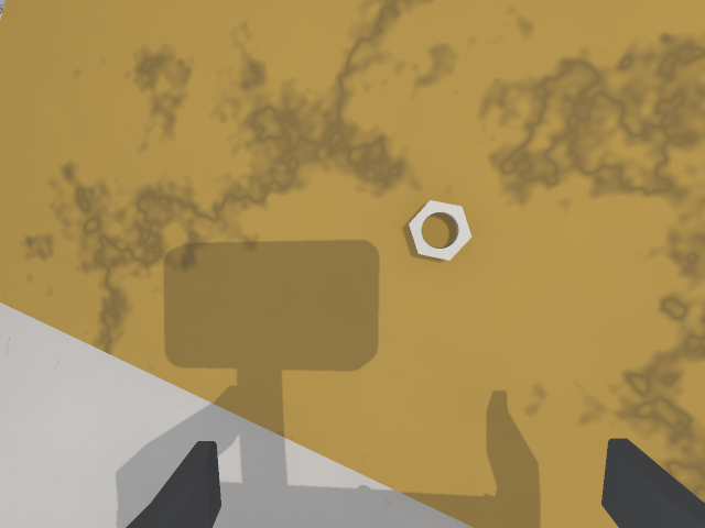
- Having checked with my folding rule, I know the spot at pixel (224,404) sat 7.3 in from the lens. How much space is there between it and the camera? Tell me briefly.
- Measured from the camera, the spot at pixel (224,404) is 7.3 in away.
